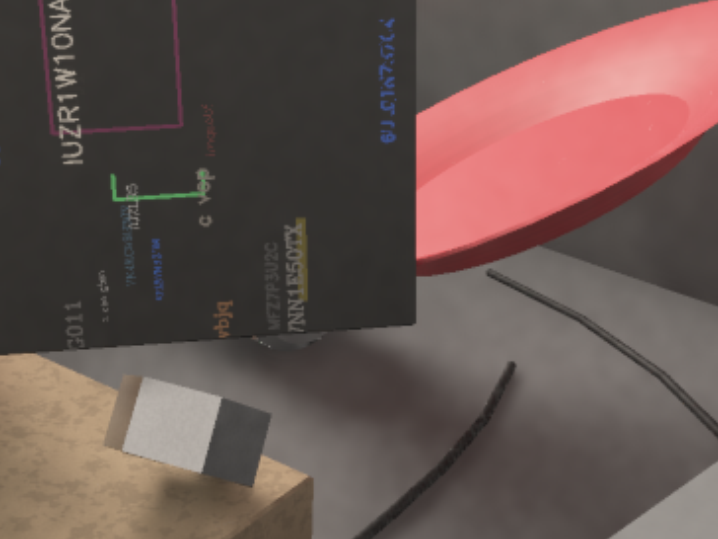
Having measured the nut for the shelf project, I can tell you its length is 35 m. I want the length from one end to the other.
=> That 35 m doesn't fit this picture. I'd estimate 35 mm.
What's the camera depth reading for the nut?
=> I'd say 254 mm.
